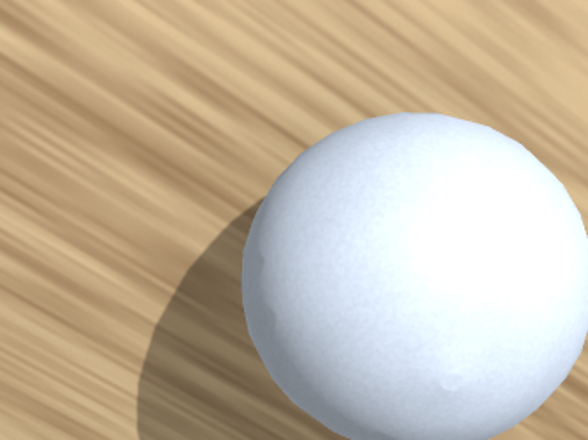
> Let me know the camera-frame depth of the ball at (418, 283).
About 4.6 inches.
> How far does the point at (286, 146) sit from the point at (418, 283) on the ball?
approx 2.1 inches
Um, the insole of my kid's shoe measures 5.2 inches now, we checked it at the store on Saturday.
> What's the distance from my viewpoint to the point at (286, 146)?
Around 6.4 inches.
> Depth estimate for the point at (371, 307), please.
The point at (371, 307) sits about 4.7 inches away.
